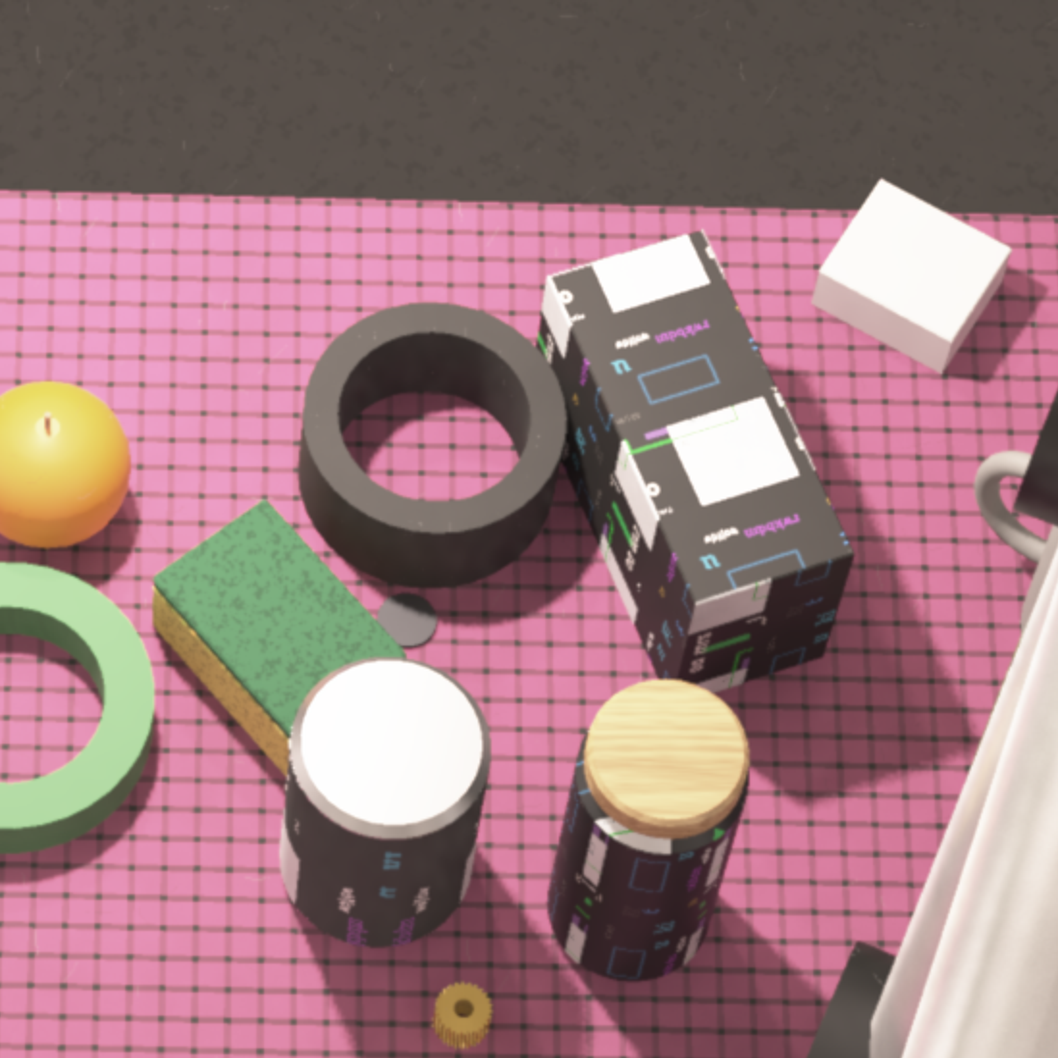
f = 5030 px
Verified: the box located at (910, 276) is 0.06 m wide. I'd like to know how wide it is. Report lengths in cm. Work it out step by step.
Real span = 6.0 cm, as given
No estimate is needed, so the answer is 6.0 cm.
